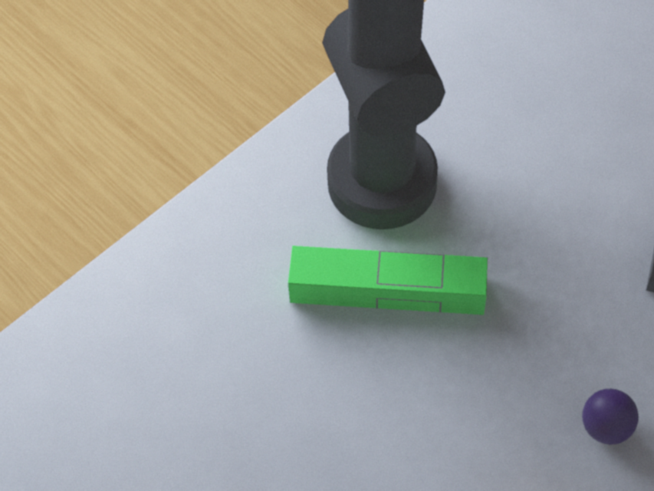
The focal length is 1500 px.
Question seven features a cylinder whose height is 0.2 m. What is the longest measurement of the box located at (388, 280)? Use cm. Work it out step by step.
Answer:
Distance ~ 139.7 cm
Endpoints: (289, 273), (486, 286)
Span in the image = sqrt((486 - 289)**2 + (286 - 273)**2) = 197 px
Real span = distance * span in the image / focal length = 139.7 * 197 / 1500 = 18.3 cm
